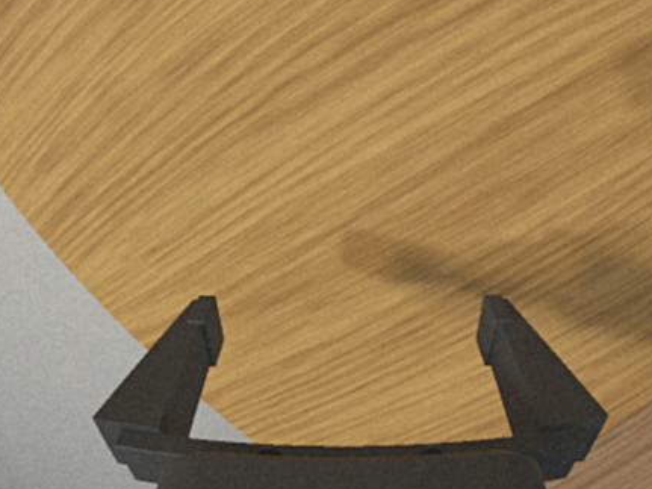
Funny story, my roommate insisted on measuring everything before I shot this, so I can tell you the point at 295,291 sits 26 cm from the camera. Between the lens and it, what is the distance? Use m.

0.26 meters.

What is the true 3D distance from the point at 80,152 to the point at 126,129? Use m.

0.032 meters.

